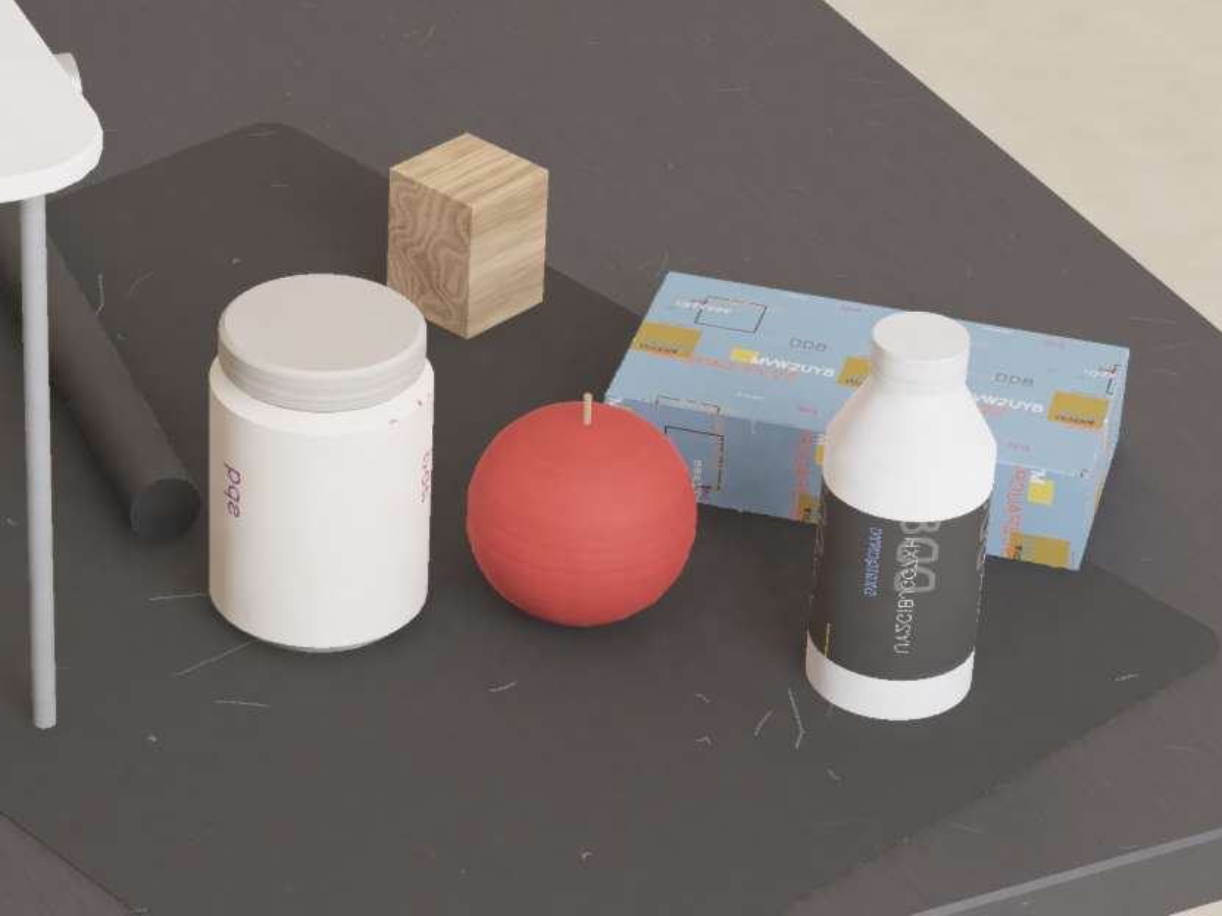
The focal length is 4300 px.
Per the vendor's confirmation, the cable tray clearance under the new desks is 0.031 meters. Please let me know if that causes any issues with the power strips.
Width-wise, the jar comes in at 0.07 meters.
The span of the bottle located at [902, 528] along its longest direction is 0.13 meters.
